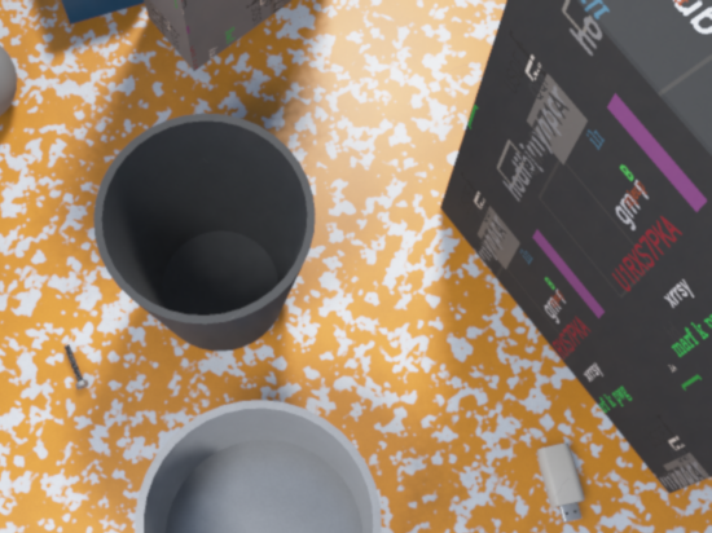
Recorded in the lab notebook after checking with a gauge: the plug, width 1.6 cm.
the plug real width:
1.6 cm.
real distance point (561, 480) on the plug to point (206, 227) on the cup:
20.4 cm.
